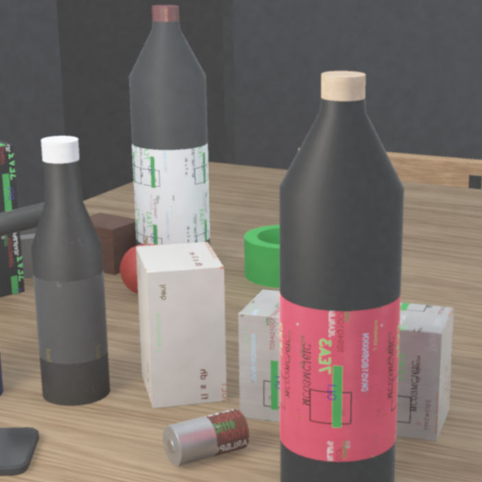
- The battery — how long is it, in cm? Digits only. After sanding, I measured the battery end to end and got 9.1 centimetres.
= 9.1
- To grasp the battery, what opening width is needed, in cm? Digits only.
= 4.3
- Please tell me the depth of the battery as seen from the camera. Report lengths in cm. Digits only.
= 119.9
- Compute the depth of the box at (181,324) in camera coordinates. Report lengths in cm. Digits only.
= 131.9
